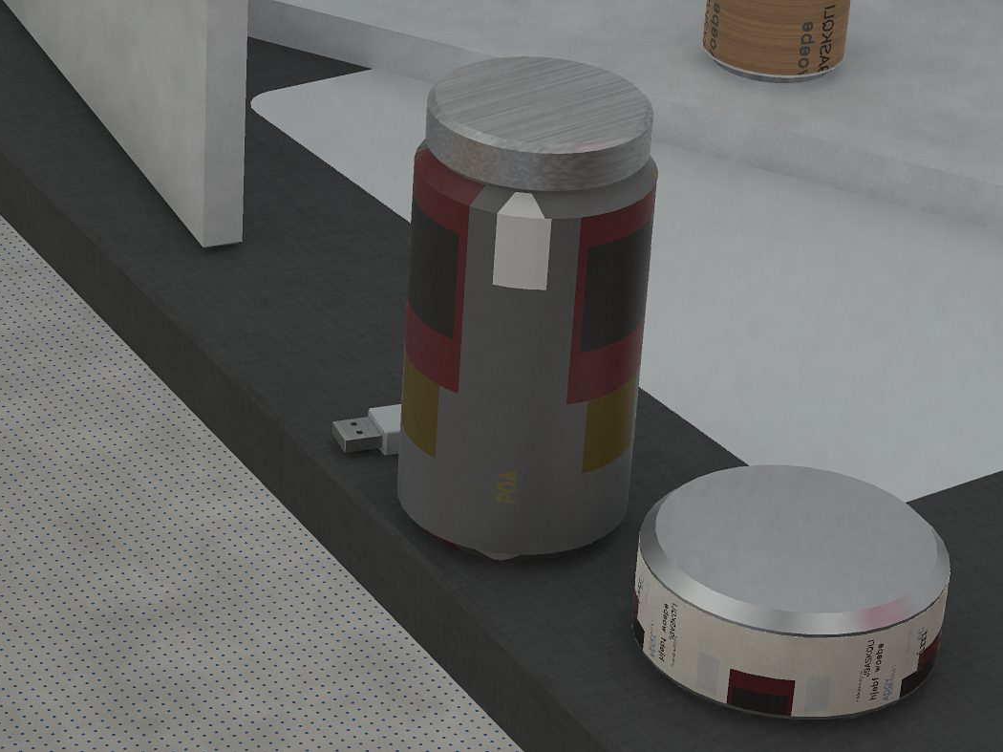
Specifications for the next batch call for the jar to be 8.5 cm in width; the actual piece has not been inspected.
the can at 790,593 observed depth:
86.6 cm.
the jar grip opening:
6.6 cm.
